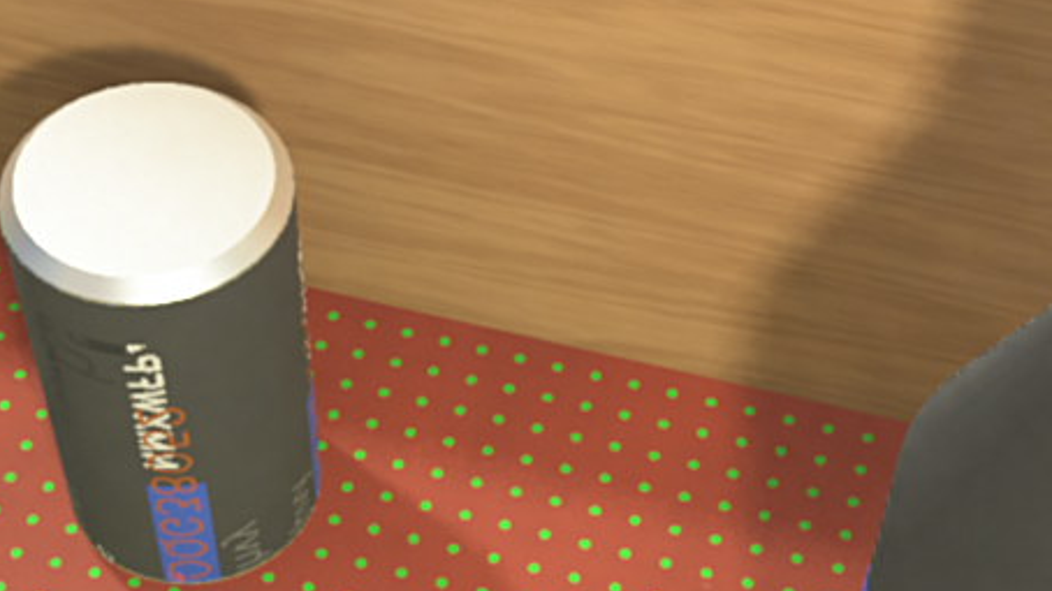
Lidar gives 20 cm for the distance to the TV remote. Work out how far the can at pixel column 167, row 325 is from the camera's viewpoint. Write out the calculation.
True size ~ 6.3 cm
Edge pixels: (38, 366), (303, 300)
Size in the image = sqrt((303 - 38)**2 + (366 - 300)**2) = 273 px
Focal length ~ 2280 px
Depth = focal length * true size / size in the image = 2280 * 6.3 / 273 = 52.6 cm
